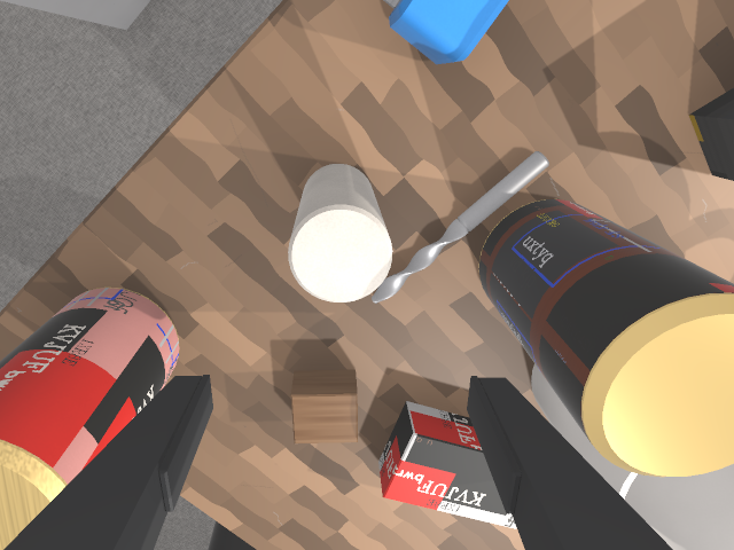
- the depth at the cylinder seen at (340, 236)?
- 6 inches
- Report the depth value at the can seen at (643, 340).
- 6 inches
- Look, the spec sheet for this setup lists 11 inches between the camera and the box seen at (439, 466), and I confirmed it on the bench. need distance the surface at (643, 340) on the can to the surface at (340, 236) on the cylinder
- 4 inches
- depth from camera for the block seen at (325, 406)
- 10 inches
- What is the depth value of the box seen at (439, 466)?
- 11 inches
